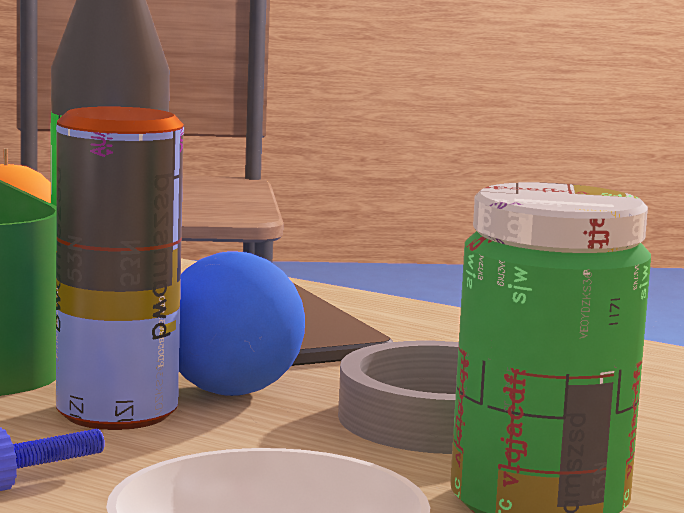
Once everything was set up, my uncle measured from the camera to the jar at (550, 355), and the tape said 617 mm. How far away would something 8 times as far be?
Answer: 4936 mm.
